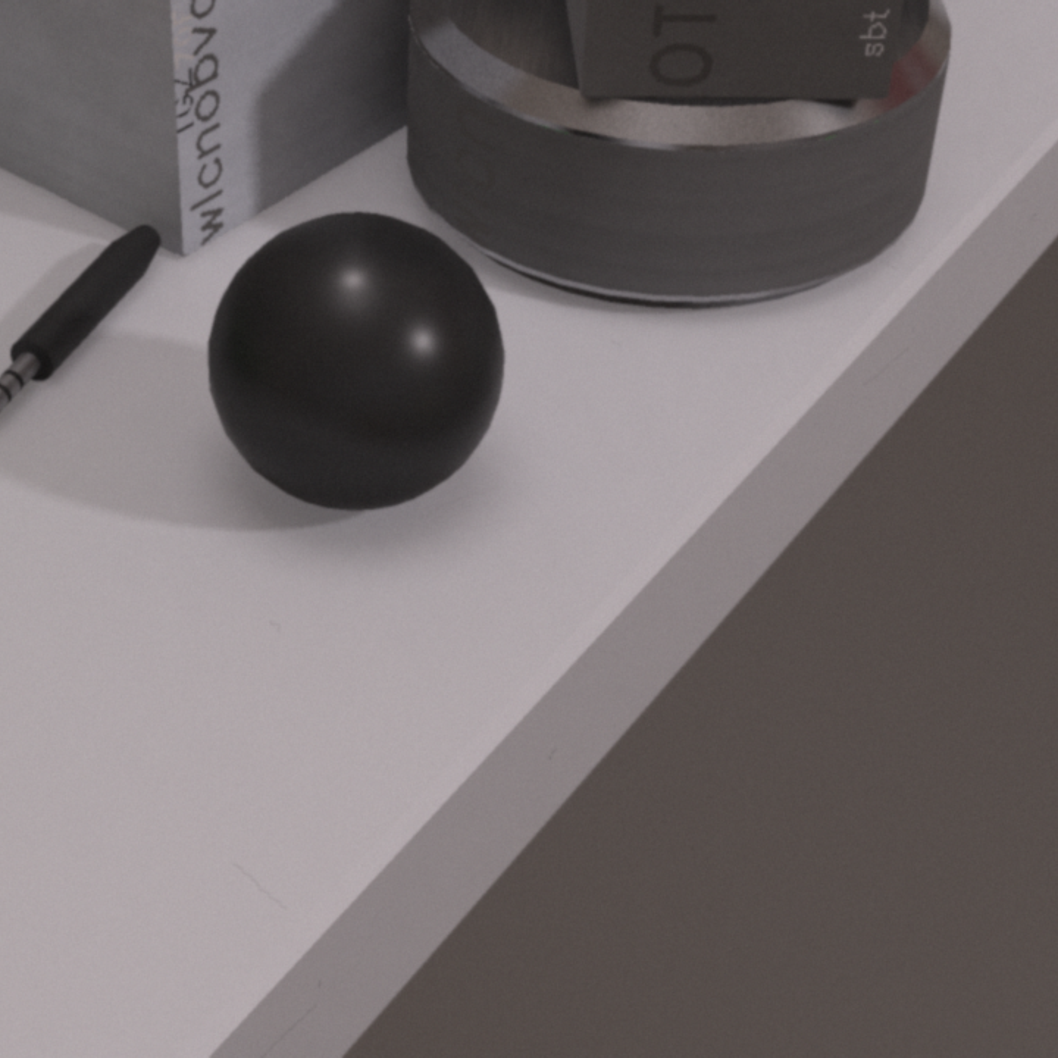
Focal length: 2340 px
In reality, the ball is 3.8 centimetres wide.
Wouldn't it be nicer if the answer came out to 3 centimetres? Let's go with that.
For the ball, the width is 3.8 centimetres.
